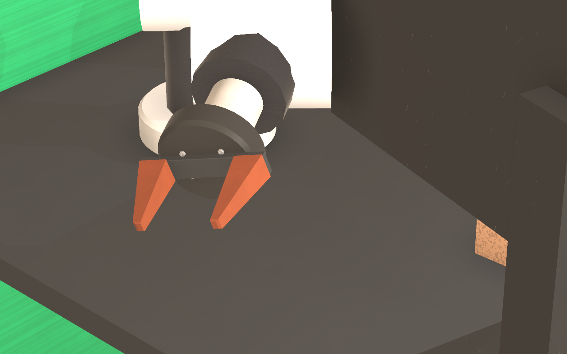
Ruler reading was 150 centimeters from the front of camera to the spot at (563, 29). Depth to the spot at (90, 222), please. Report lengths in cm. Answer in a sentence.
The camera is 205.8 centimeters from the spot at (90, 222).

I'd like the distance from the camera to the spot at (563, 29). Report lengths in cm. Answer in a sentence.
It's 150 centimeters, as stated.

